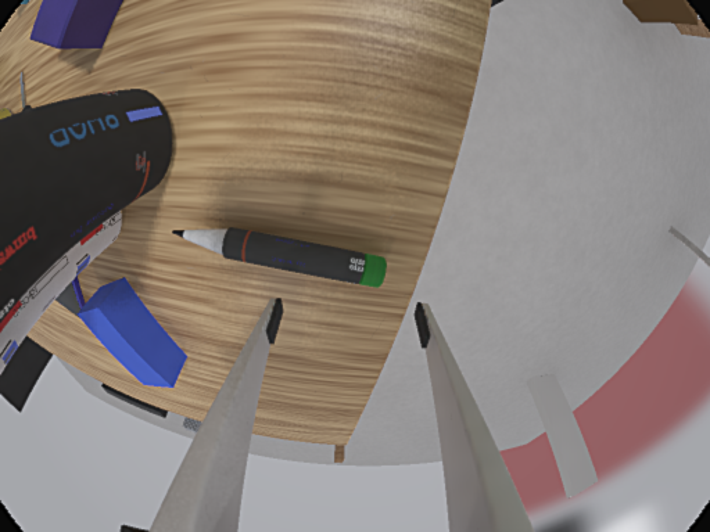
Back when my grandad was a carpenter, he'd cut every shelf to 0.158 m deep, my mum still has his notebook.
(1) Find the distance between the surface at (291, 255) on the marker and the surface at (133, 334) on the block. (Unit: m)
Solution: approximately 0.136 m
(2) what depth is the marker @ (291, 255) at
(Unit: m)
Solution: approximately 0.11 m
